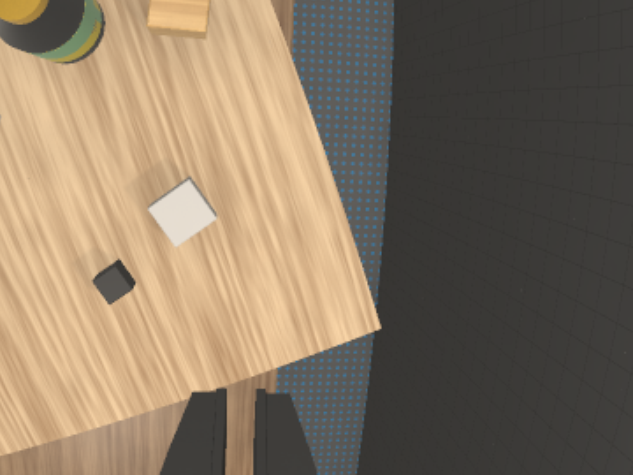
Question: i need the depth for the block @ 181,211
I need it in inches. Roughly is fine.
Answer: About 15 inches.

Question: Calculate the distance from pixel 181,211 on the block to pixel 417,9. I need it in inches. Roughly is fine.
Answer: About 37 inches apart.

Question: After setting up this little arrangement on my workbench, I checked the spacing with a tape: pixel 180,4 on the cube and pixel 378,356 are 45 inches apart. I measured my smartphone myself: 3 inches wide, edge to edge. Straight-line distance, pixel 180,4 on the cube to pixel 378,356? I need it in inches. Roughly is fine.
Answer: I'll go with the given 45 inches.

